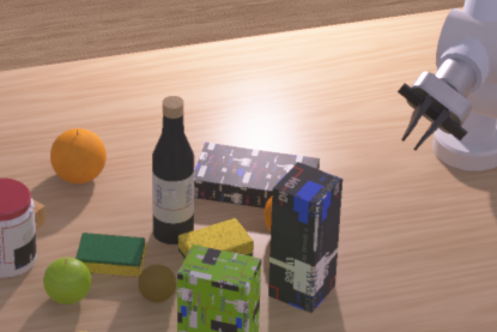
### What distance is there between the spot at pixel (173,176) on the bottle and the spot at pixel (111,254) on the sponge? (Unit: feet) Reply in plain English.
Measured point to point, the spot at pixel (173,176) on the bottle and the spot at pixel (111,254) on the sponge are 0.5 feet apart.

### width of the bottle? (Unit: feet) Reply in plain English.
In reality, the bottle is 0.2 feet wide.

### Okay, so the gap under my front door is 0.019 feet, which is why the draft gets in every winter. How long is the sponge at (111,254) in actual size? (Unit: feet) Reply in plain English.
The overall length of the sponge at (111,254) works out to 0.3 feet.

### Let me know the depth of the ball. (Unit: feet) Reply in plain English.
Relative to the camera, the ball sits at a depth of 9 feet.

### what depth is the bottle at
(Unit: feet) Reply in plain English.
The depth of the bottle is 9.2 feet.

